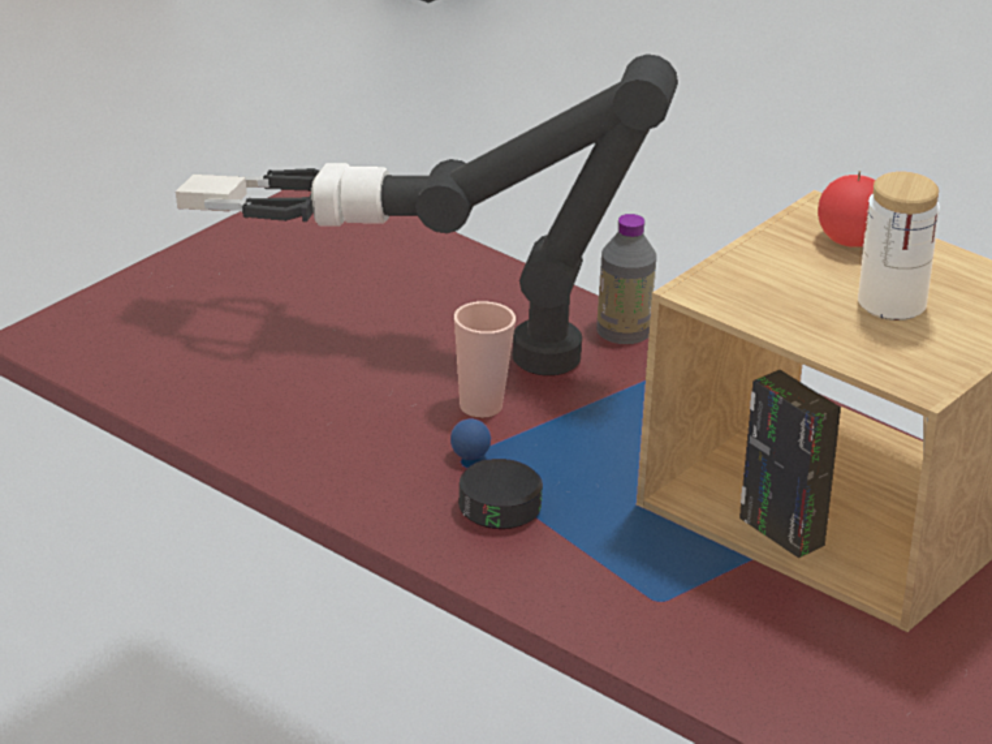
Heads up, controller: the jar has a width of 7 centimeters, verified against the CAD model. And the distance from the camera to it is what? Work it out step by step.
True size = 7.0 cm, as given
Edge pixels: (865, 242), (934, 250)
Size in the image = √((934 − 865)² + (250 − 242)²) = 69 px
Focal length ≈ 2950 px
Distance from the camera = focal length × true size / size in the image = 2950 × 7.0 / 69 = 299.3 cm
